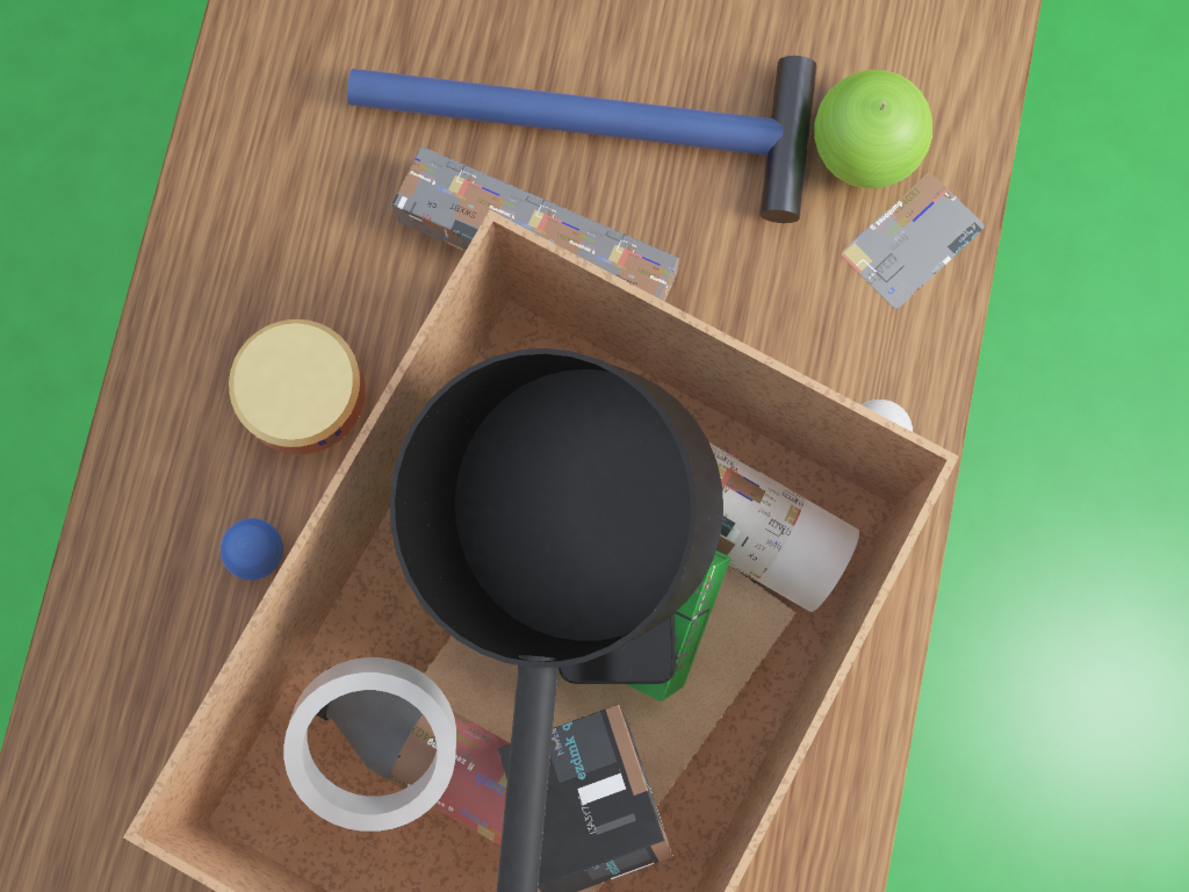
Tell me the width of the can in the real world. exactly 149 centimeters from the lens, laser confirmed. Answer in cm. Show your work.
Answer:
Depth ≈ 149.0 cm (as stated)
Edge pixels: (250, 339), (345, 434)
Size in the image = √((345 - 250)² + (434 - 339)²) = 134 px
Focal length ≈ 1660 px
Real size = depth × size in the image / focal length = 149.0 × 134 / 1660 = 12.0 cm
